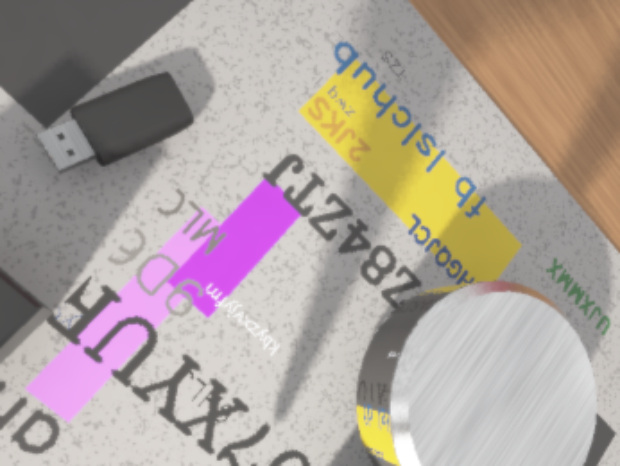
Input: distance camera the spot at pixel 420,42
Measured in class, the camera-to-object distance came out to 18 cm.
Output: 18 cm.
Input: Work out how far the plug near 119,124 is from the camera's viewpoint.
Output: Roughly 13.8 cm.
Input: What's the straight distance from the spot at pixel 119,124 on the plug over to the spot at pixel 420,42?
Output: Roughly 9.3 cm.
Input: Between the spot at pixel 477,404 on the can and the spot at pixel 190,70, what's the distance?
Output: Roughly 11 cm.
